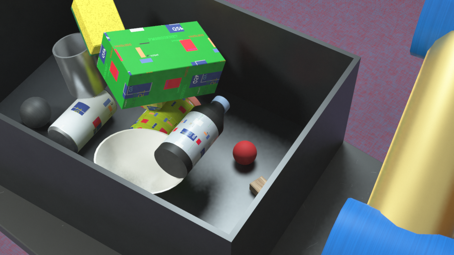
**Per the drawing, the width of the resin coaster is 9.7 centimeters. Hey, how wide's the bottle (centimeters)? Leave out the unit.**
6.1

